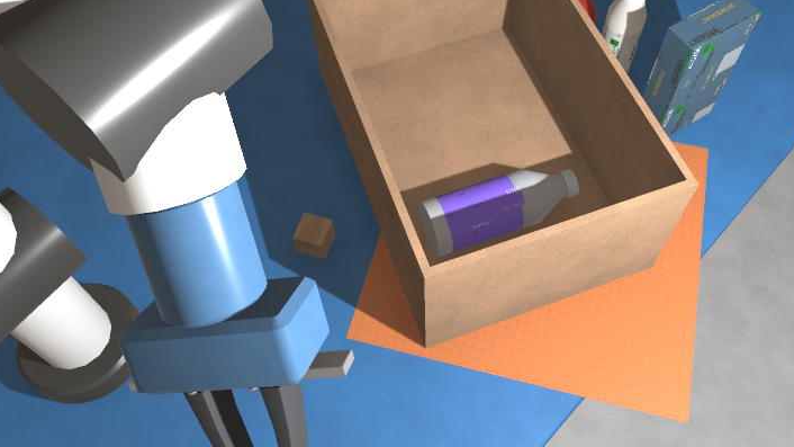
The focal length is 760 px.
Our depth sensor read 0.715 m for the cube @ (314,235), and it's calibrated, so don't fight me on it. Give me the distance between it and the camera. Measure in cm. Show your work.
Distance: about 71.5 cm (as stated)
No estimate is needed, so the answer is 71.5 cm.
